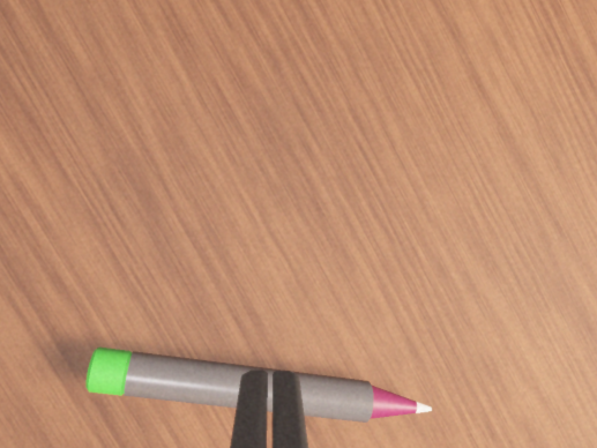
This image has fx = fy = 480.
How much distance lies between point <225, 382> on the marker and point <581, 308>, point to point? approx. 146 mm
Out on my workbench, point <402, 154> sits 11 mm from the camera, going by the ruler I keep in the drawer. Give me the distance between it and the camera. About 183 mm, going by the photo. Is 11 mm a typo?
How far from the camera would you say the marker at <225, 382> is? approx. 155 mm
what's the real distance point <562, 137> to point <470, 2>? approx. 65 mm
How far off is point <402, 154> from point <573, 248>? approx. 82 mm
